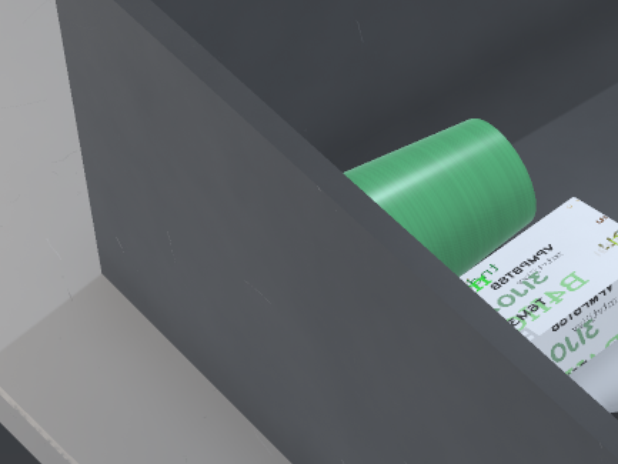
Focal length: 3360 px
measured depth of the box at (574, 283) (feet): 5
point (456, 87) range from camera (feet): 5.7
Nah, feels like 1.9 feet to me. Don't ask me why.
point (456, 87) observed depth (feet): 5.7
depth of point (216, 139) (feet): 4.8
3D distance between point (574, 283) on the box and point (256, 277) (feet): 0.5
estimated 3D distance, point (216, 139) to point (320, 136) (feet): 0.8
